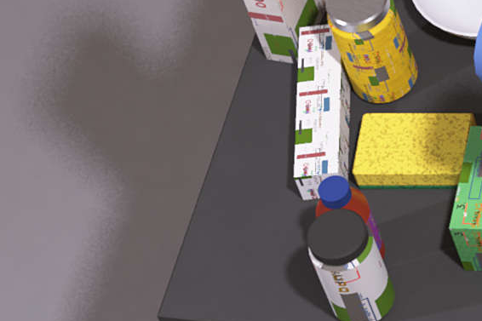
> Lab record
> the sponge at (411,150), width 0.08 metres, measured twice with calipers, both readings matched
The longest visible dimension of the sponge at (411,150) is 0.11 metres.
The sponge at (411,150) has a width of 0.08 metres.
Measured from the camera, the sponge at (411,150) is 3.9 metres away.
